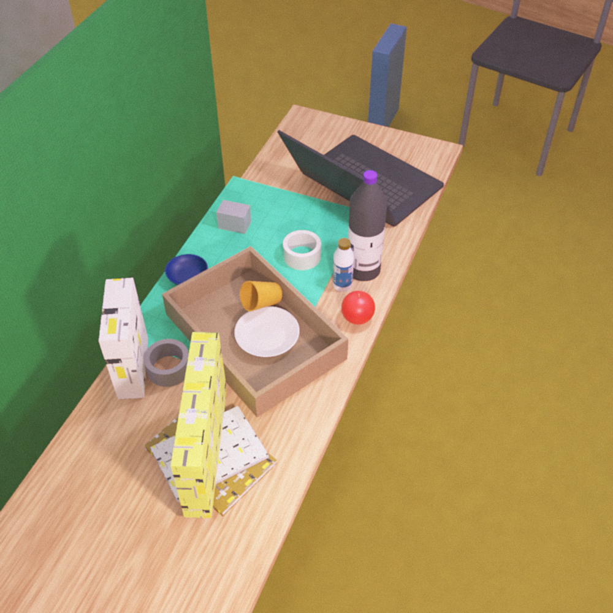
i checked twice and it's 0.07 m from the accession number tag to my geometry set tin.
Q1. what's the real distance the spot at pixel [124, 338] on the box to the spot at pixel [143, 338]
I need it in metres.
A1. 0.21 m

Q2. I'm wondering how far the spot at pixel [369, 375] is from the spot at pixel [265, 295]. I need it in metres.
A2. 1.03 m

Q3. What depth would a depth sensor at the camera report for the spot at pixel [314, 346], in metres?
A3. 1.87 m

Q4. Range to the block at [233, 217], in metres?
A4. 2.09 m

